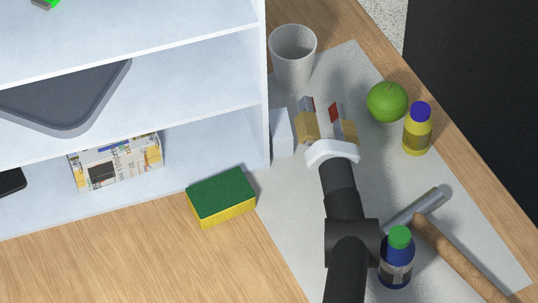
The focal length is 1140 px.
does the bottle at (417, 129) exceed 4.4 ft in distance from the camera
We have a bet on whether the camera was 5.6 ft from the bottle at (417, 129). Yep.
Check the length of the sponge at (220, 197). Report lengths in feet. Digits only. 0.3
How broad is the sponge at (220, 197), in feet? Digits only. 0.2
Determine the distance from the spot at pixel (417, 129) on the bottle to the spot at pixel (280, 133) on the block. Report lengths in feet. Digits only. 0.7
